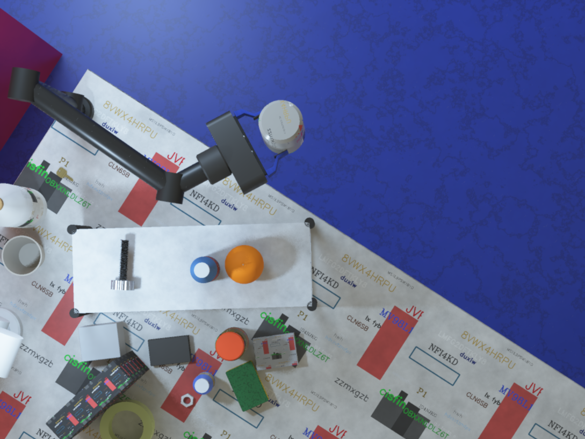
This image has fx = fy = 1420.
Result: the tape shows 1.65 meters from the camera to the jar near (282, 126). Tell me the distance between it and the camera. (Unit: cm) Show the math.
Depth ≈ 165.0 cm (your figure)
Answer: 165.0 cm
